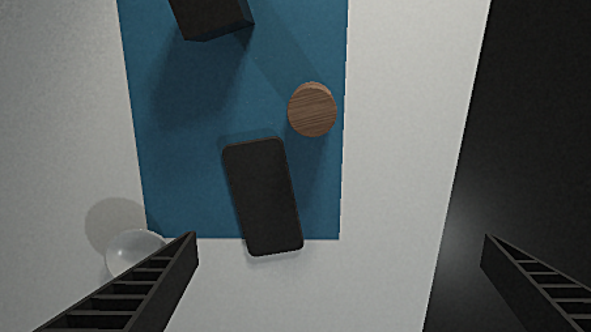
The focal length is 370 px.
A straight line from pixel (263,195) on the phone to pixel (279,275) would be 12.2 cm long.
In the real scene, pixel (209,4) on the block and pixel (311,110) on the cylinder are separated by 13.5 cm, point to point.
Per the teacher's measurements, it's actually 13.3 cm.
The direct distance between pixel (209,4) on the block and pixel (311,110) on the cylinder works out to 13.3 cm.
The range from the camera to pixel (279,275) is 50.2 cm.
